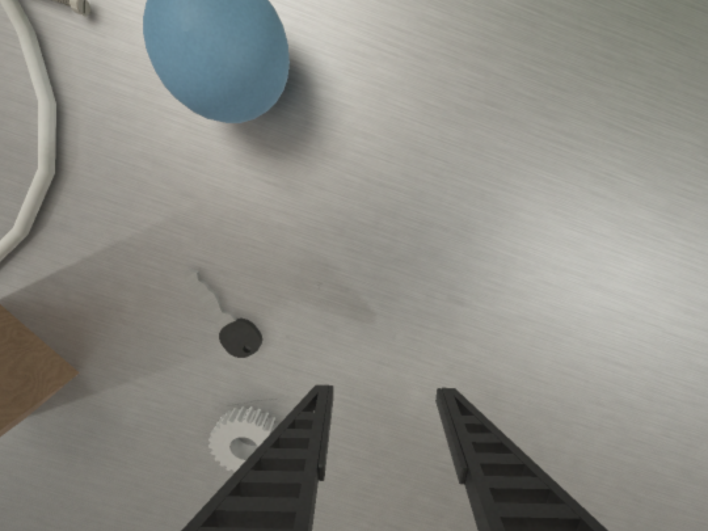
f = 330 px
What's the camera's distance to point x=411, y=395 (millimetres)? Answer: Approx. 159mm.
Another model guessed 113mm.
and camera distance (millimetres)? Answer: Approx. 159mm.
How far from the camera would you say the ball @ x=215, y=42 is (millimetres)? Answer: Approx. 84mm.
